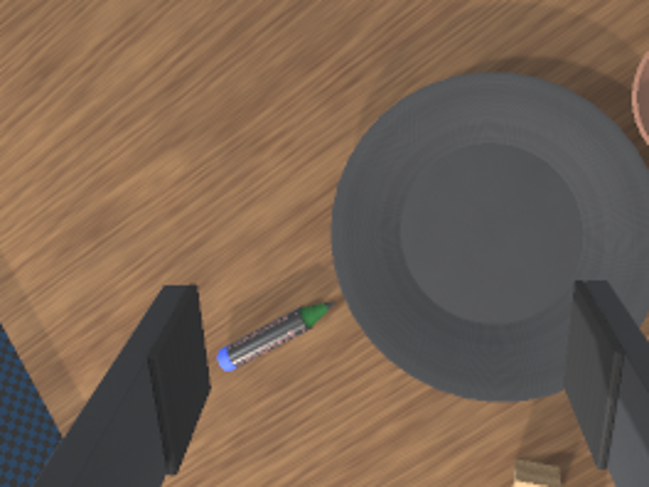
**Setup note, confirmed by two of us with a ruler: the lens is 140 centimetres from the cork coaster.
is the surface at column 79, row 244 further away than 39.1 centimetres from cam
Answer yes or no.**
Yes

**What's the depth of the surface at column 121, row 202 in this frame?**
Approx. 49.7 centimetres

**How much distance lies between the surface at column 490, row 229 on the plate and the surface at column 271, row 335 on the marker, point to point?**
Approx. 17.6 centimetres

